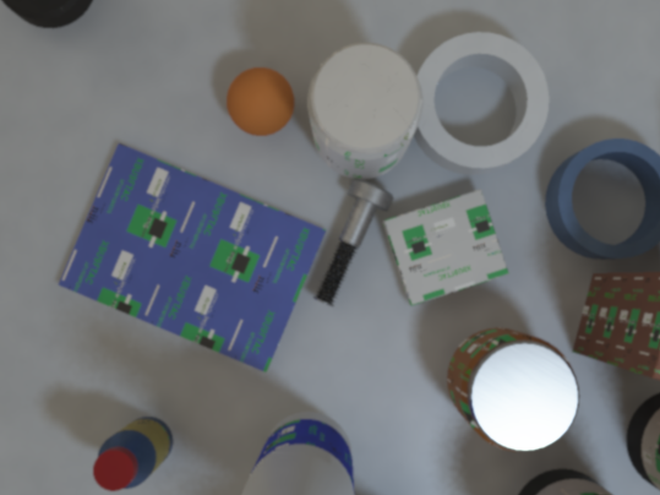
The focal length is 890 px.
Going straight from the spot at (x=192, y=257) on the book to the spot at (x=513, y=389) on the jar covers 29.2 cm.
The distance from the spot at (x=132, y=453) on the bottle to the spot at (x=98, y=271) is 17.4 cm.
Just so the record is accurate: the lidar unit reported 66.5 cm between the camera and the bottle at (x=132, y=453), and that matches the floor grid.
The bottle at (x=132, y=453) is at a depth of 66.5 cm.
